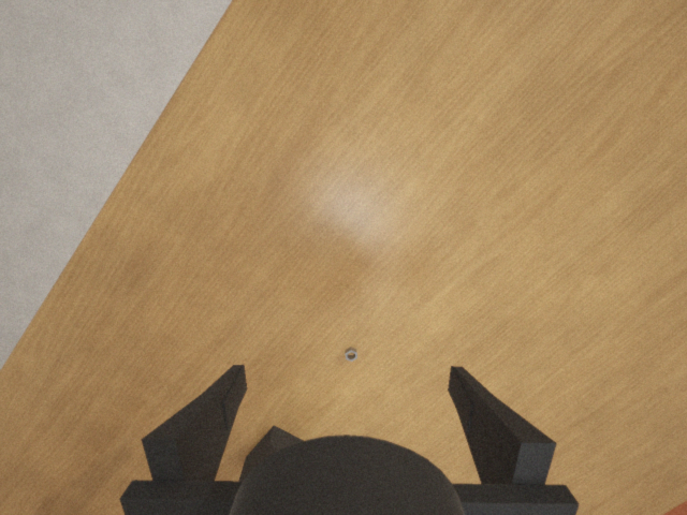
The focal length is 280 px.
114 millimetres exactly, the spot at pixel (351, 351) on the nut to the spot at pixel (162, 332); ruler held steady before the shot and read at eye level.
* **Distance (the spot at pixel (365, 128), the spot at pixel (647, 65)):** 136 millimetres.
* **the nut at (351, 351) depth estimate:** 173 millimetres.
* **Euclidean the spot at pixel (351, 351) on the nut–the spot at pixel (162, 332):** 114 millimetres.
